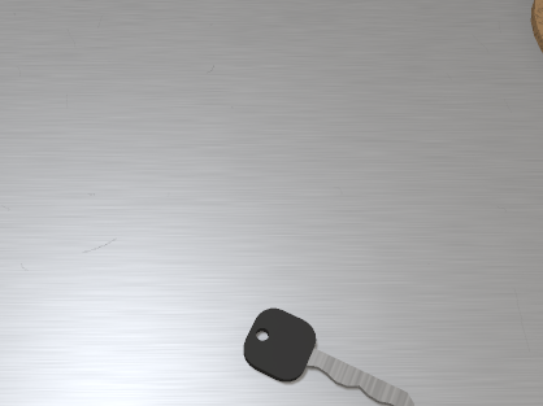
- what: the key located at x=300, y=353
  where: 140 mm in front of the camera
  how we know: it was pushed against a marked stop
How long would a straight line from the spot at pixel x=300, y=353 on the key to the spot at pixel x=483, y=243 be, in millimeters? 58
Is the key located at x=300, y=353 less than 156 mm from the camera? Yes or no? yes
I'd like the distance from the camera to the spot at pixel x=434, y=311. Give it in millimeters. 150
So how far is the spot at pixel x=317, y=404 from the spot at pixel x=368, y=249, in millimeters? 41
